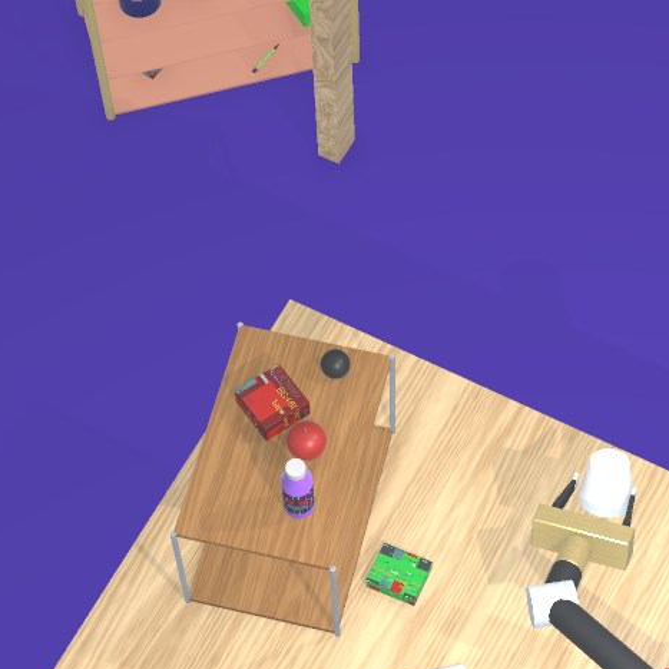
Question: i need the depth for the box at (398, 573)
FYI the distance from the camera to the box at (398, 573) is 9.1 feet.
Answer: The stated value is 9.1 feet.

